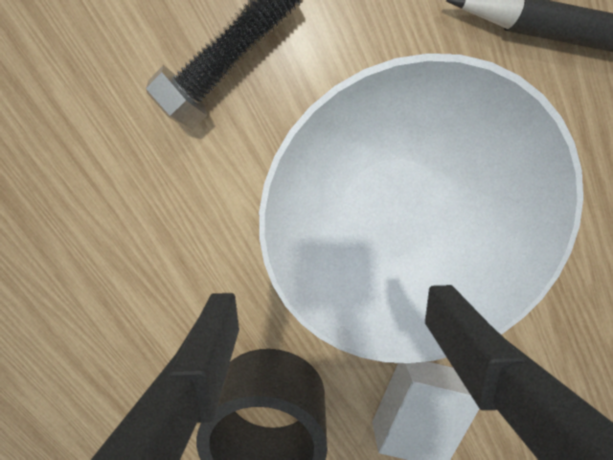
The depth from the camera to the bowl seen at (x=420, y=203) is 20.5 cm.
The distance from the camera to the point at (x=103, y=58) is 18.7 cm.
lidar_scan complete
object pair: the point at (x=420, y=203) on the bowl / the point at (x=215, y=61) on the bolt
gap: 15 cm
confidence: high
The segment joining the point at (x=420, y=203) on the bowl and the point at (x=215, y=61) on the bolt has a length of 15 cm.
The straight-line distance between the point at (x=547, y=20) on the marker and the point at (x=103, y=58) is 25.2 cm.
